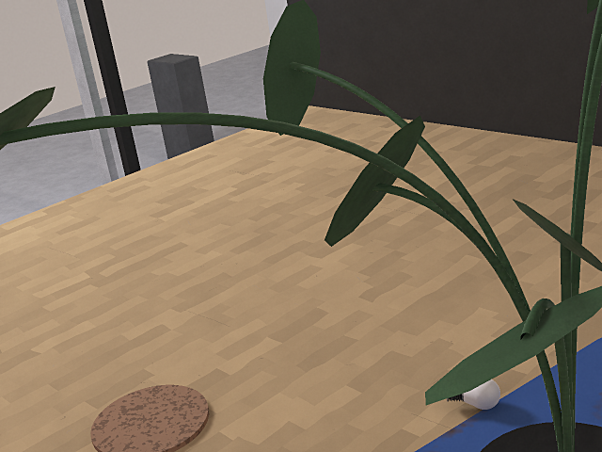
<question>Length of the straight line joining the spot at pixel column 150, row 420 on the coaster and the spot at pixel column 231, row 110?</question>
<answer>398.2 centimeters</answer>
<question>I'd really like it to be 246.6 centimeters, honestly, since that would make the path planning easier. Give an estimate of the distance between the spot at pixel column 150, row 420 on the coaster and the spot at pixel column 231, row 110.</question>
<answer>398.2 centimeters</answer>
